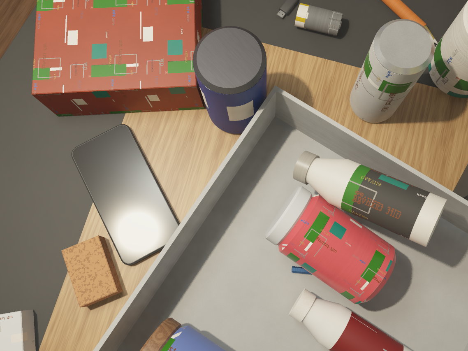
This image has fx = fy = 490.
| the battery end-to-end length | 51 mm |
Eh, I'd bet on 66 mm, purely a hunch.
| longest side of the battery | 51 mm |
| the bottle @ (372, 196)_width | 43 mm |
